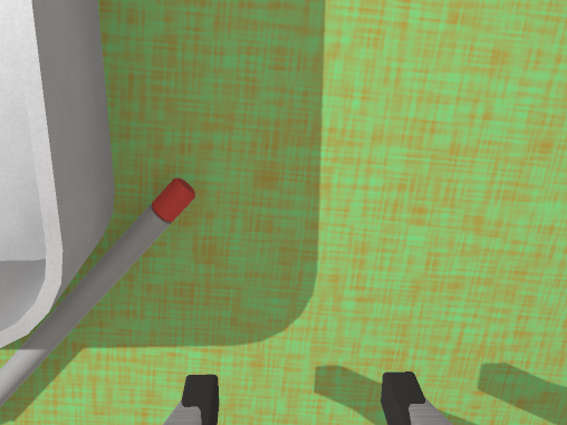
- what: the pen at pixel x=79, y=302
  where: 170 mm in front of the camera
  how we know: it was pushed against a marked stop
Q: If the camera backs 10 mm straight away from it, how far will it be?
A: That would be 180 mm.
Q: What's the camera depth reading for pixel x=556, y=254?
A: The z-distance from the camera to pixel x=556, y=254 is 185 mm.
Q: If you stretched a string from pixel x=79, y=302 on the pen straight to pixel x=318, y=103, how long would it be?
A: Measured point to point, pixel x=79, y=302 on the pen and pixel x=318, y=103 are 94 mm apart.
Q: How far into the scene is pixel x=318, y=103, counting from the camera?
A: The camera sees pixel x=318, y=103 at a depth of 166 mm.
